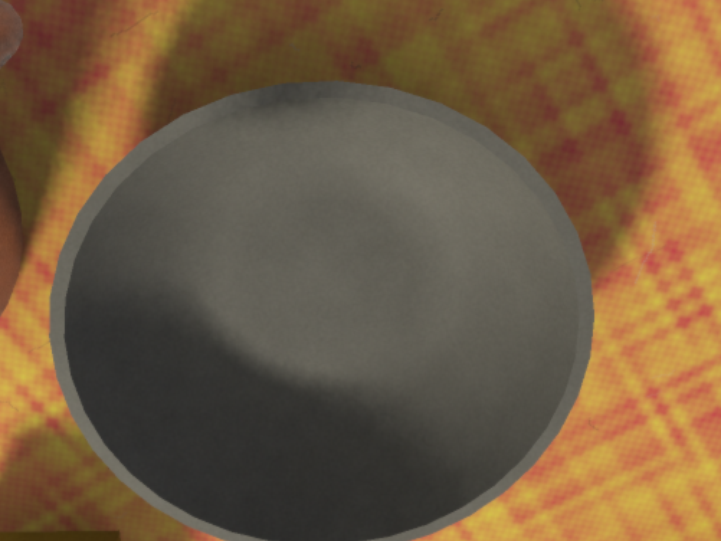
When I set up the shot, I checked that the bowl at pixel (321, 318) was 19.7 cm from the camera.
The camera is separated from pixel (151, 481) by 18.5 cm.
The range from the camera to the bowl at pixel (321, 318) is 19.7 cm.
